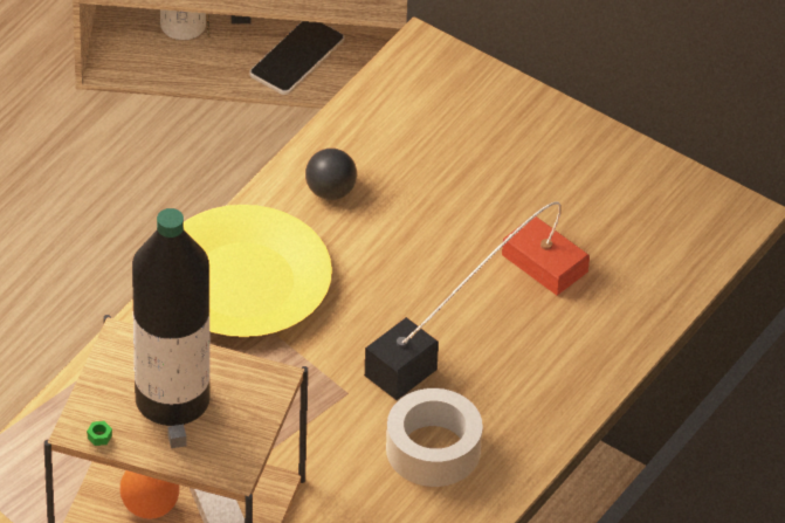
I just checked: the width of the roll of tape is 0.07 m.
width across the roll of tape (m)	0.07
